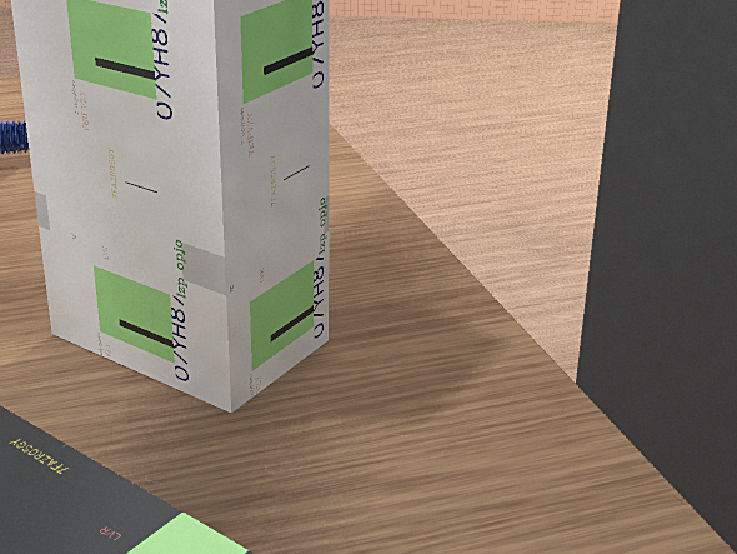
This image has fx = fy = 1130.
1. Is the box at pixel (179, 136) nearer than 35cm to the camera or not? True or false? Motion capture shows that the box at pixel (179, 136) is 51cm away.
false
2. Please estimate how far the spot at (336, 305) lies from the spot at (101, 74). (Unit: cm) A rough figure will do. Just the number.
21
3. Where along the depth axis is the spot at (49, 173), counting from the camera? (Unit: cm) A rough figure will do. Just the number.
57
